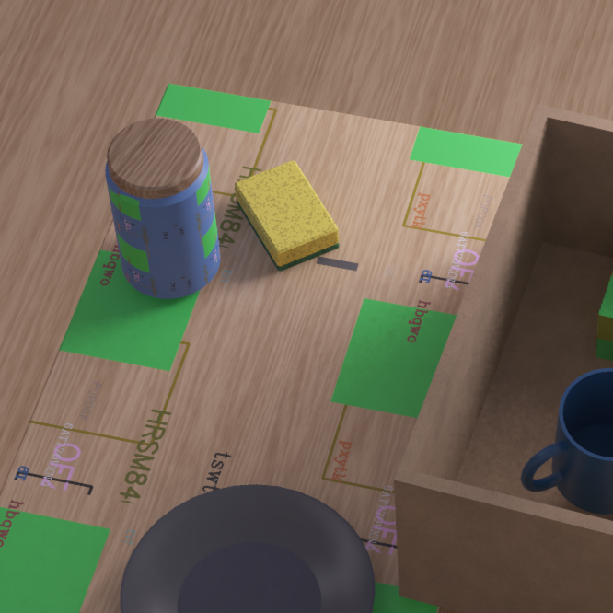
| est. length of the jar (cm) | 17 |
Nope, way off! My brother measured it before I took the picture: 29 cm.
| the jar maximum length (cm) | 29 |
